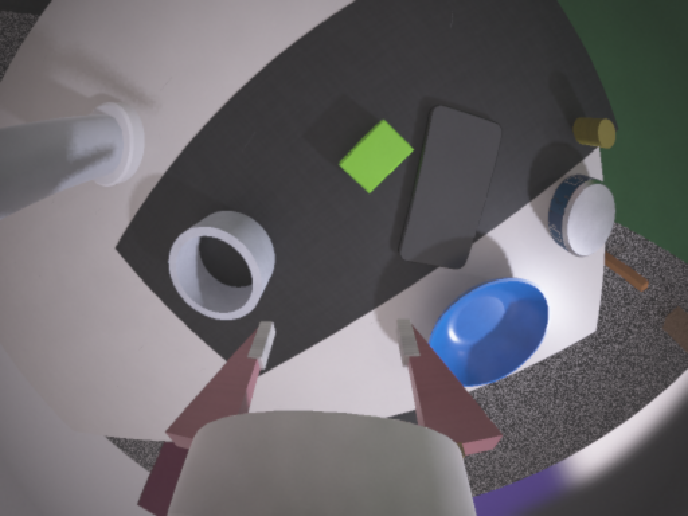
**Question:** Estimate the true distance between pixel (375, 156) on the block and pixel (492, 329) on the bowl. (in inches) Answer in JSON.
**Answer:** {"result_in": 9.6}

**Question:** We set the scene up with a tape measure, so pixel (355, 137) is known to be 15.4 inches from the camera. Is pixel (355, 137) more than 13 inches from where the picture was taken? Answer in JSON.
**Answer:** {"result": true}

